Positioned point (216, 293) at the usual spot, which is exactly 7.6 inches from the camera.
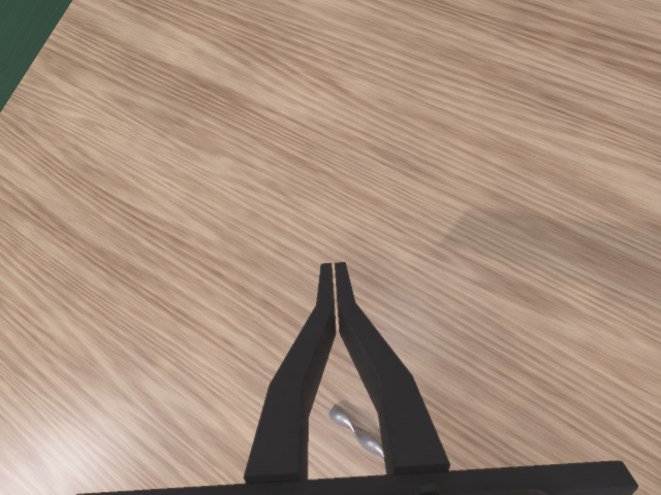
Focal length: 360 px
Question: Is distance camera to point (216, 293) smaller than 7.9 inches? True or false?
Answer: True.

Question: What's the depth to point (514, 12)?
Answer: 7.4 inches.

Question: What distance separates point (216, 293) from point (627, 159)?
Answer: 8.3 inches.

